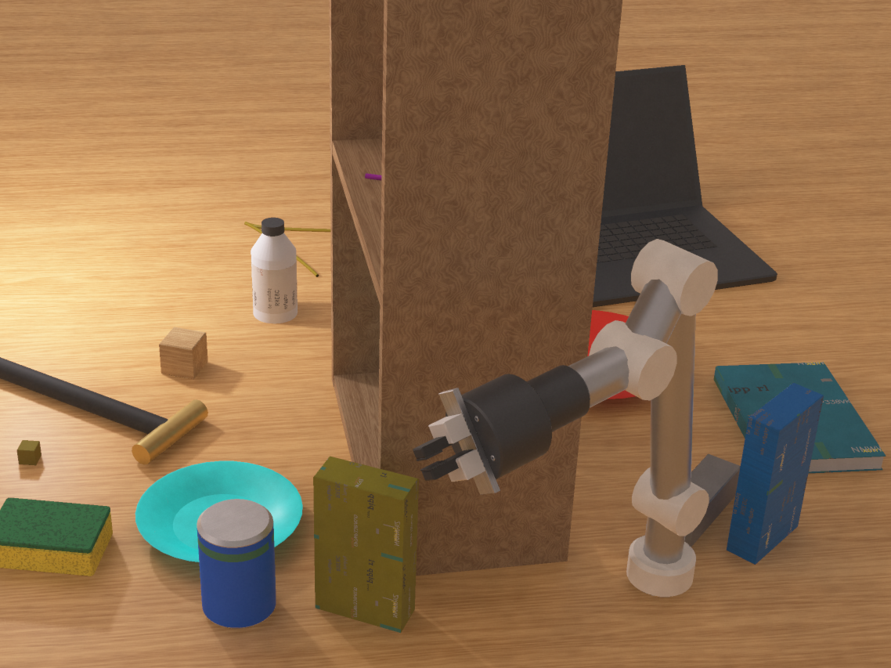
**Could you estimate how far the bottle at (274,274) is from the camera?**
About 191 centimetres.

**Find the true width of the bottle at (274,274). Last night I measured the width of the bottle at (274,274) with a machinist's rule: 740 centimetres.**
Roughly 6 centimetres. The 740 centimetres figure must have the wrong number or unit.

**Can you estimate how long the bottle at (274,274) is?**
About 14 centimetres.

